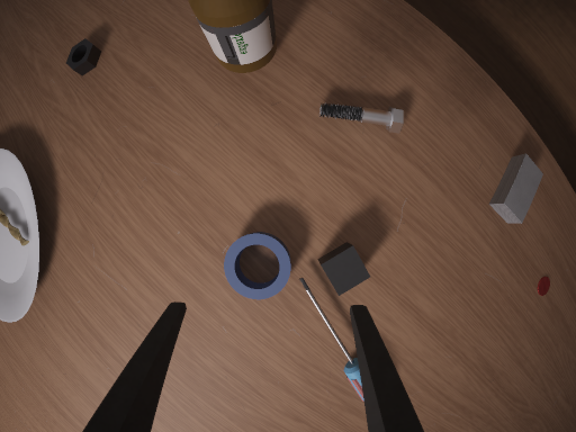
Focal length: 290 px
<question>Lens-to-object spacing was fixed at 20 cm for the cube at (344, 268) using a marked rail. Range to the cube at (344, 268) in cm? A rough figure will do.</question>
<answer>20 cm</answer>
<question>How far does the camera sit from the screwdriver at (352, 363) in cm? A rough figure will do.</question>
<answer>21 cm</answer>
